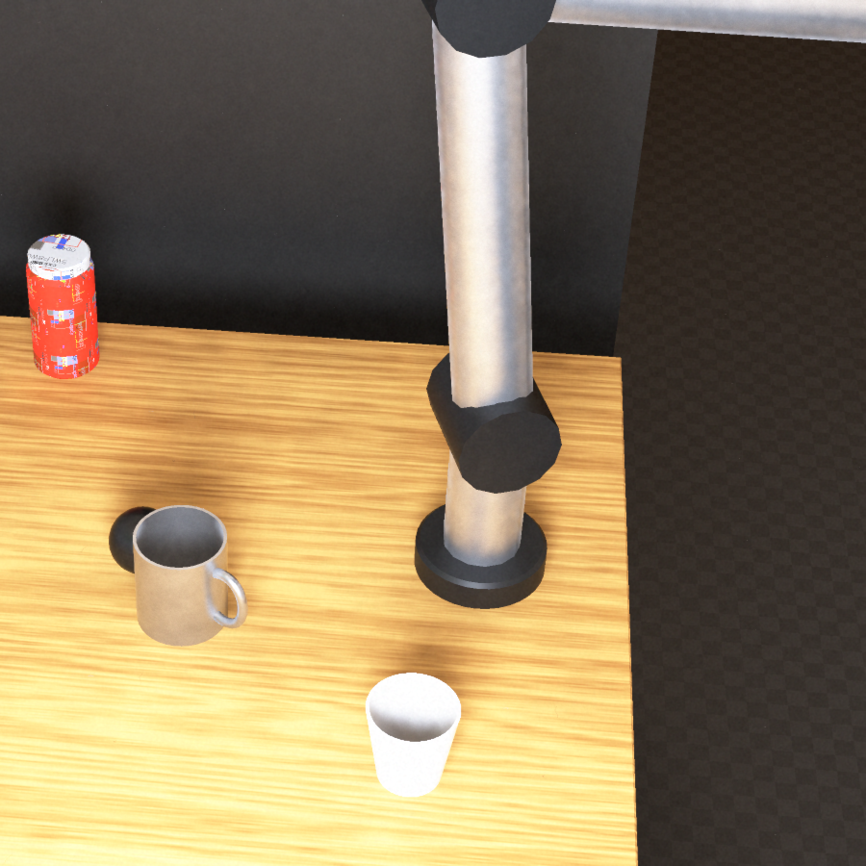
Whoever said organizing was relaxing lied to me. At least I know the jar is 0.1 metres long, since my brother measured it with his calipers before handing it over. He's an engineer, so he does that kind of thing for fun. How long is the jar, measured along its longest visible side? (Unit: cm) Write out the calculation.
Actual span ≈ 10.0 cm (as stated)
So the length is 10.0 cm.
